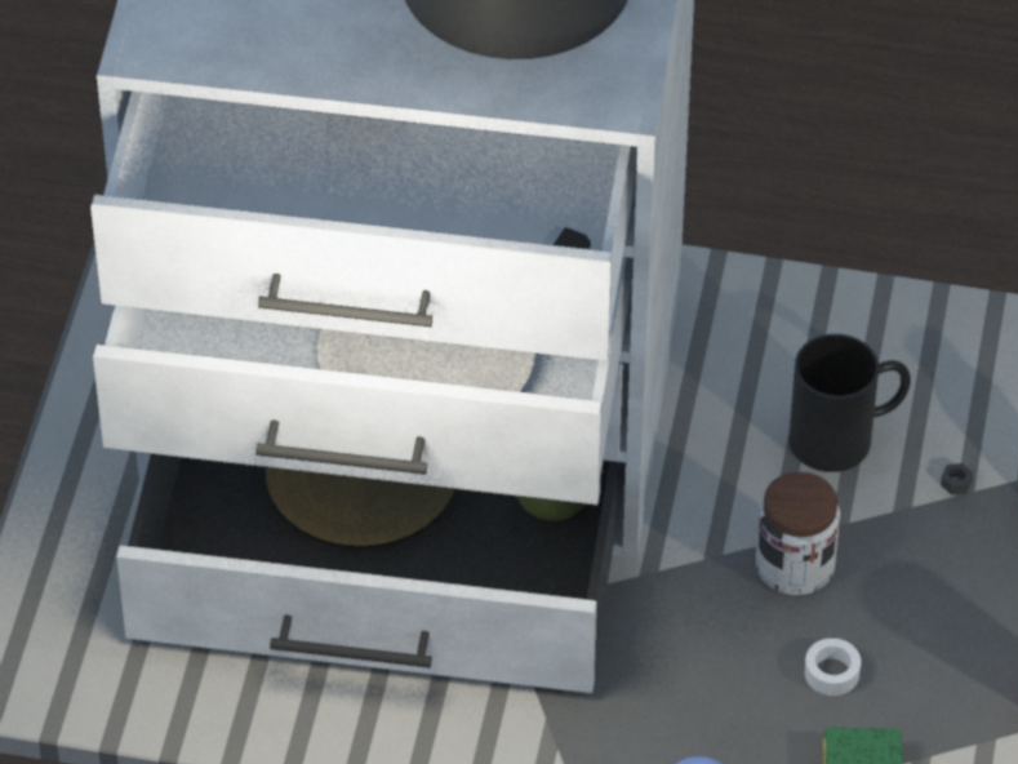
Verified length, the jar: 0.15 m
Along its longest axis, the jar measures 0.15 m.
